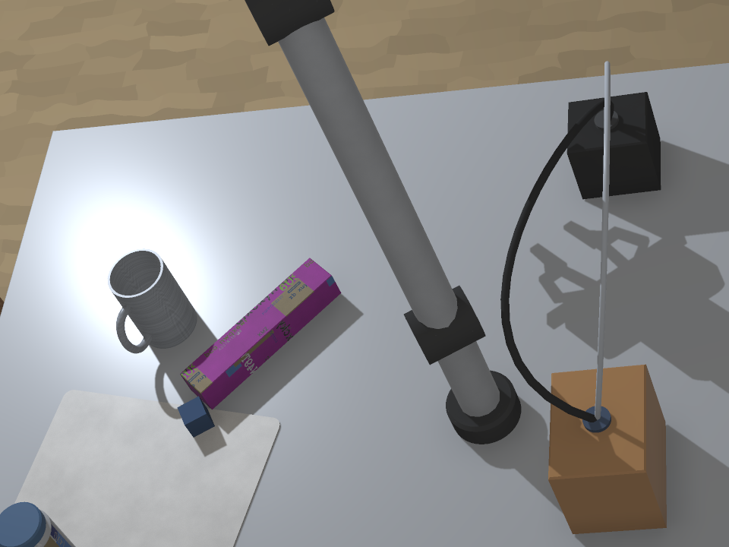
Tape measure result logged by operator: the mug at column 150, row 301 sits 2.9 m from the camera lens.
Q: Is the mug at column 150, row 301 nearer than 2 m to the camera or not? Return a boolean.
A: False
